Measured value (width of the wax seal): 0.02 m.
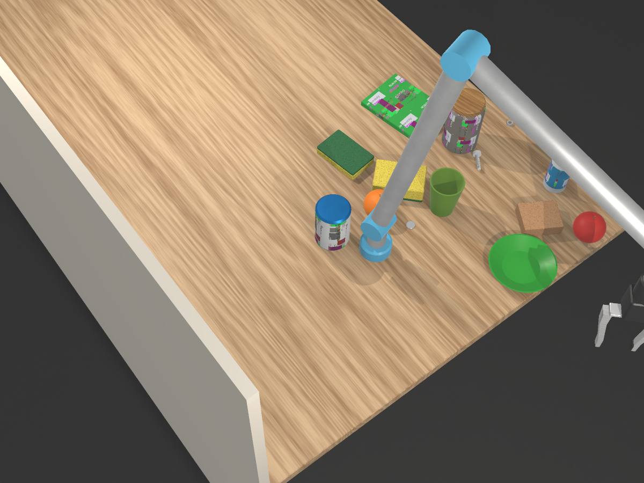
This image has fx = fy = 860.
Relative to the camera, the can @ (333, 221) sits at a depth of 1.73 m.
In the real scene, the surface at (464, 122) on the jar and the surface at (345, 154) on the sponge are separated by 0.27 m, point to point.
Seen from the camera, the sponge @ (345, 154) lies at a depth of 1.93 m.
